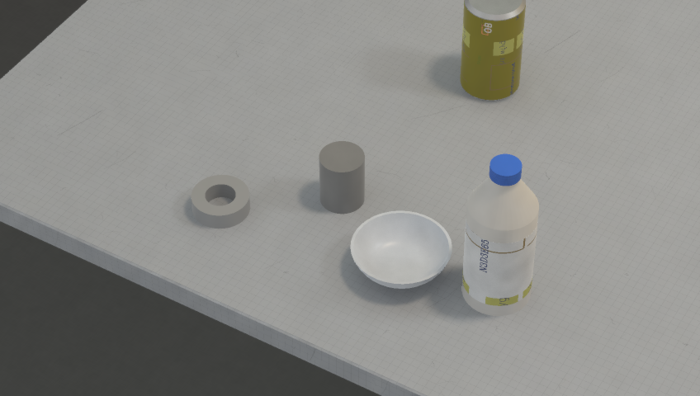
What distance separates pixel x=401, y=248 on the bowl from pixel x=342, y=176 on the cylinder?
My estimate is 0.09 meters.
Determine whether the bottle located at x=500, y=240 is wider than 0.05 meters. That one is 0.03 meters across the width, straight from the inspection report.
No
